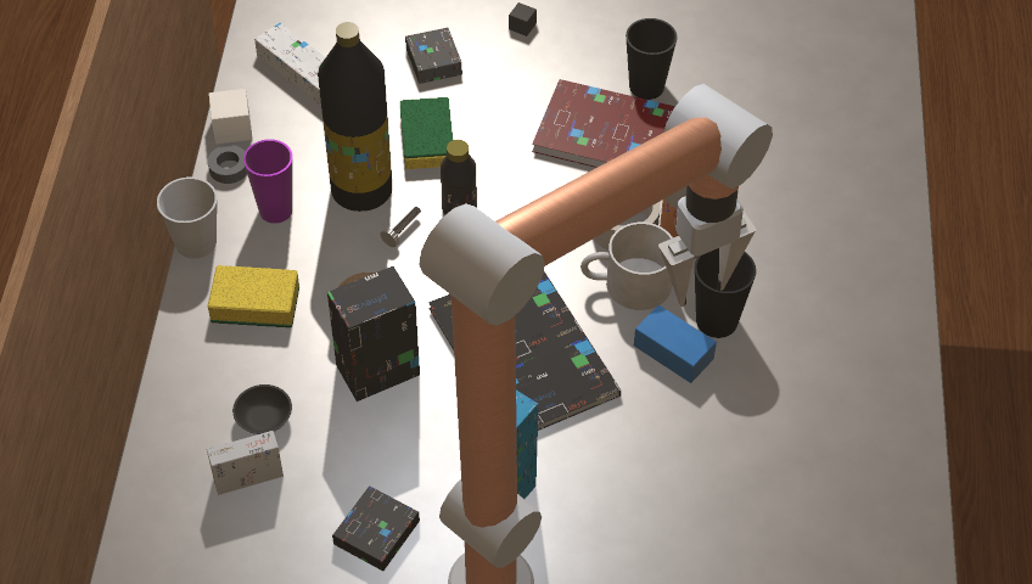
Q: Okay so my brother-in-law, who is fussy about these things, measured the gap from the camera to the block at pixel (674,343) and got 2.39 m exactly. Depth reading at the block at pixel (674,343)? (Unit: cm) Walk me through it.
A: Depth ≈ 239.0 cm (given)
So the depth is 239.0 cm.
